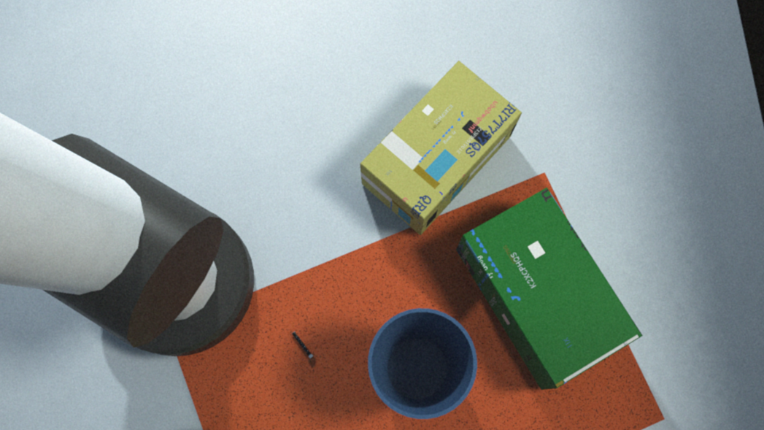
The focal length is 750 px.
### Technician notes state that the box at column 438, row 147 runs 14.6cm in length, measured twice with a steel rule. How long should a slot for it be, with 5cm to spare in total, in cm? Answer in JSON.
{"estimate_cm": 19.6}

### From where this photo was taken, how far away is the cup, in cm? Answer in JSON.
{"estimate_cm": 69.9}

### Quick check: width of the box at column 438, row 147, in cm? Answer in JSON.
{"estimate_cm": 8.3}

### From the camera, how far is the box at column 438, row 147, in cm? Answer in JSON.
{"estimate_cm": 68.1}

